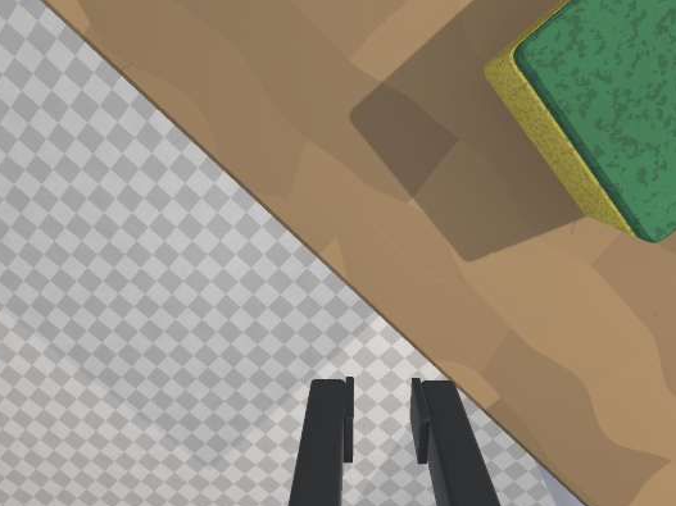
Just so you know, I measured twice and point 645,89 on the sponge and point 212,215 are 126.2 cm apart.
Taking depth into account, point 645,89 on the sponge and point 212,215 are 126.2 cm apart.
